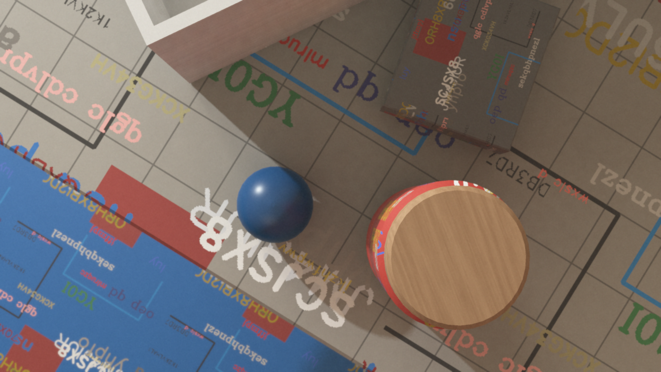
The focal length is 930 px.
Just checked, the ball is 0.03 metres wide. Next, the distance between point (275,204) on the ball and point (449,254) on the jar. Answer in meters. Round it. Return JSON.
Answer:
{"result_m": 0.09}
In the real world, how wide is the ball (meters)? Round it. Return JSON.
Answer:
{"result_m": 0.03}
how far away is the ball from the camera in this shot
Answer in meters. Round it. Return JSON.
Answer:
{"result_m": 0.36}
